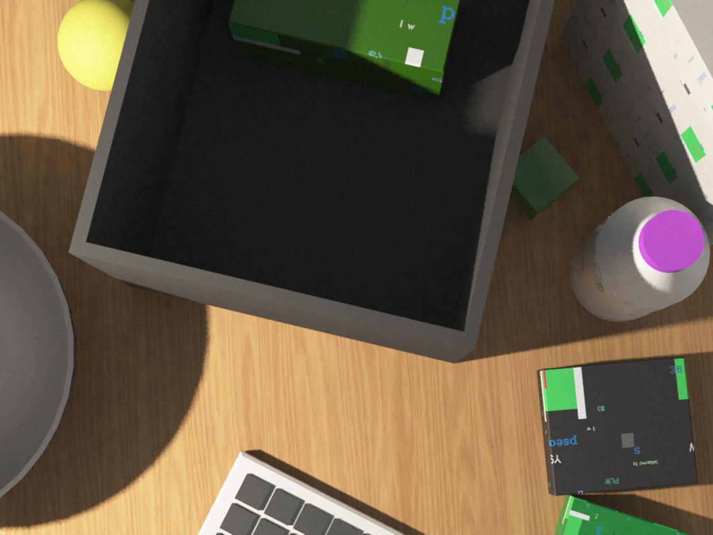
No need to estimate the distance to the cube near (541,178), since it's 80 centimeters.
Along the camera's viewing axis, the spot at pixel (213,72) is 83.9 centimeters out.
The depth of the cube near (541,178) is 80 centimeters.
